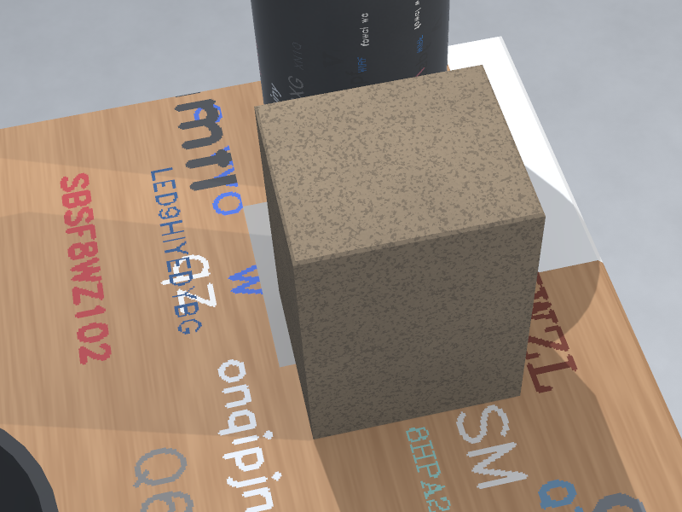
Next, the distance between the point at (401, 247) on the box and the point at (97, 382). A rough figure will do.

About 13 cm

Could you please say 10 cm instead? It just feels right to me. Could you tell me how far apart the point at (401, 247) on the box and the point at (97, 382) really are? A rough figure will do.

About 13 cm

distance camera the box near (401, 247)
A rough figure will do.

About 32 cm

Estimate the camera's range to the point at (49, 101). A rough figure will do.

About 151 cm

